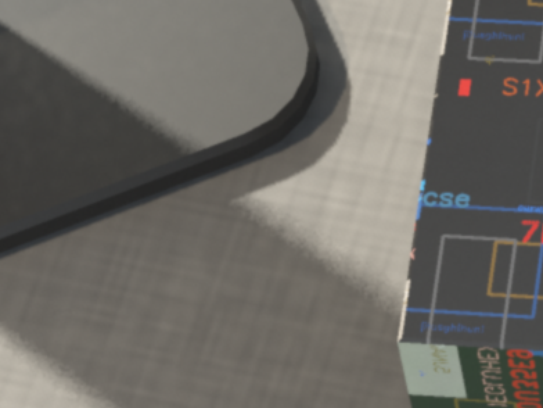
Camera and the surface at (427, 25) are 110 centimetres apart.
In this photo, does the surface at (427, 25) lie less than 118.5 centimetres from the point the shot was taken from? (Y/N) Y
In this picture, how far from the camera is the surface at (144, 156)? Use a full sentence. The surface at (144, 156) sits 108.2 centimetres from the camera.
